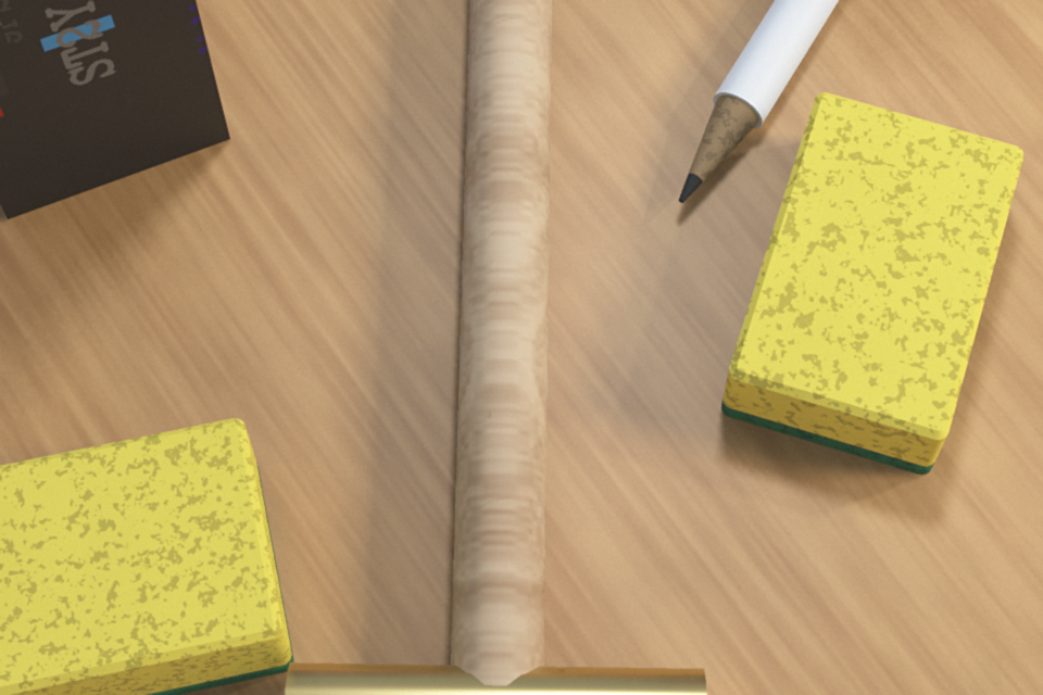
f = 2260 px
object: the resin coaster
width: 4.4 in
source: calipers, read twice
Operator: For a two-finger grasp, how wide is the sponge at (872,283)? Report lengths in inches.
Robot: 2.4 in, roughly.
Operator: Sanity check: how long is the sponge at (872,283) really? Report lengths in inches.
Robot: It's 3.9 in long.
